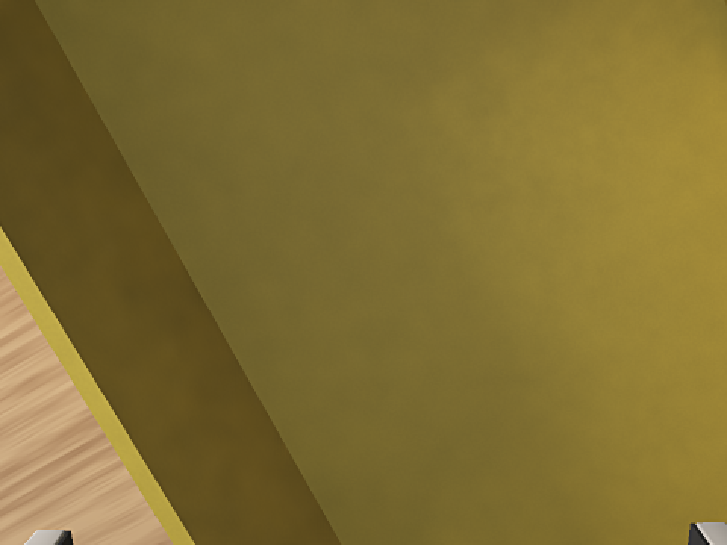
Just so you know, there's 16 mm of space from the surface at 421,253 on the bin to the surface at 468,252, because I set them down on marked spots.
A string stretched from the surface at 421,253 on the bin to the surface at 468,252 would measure 16 mm.
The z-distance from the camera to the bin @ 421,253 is 248 mm.
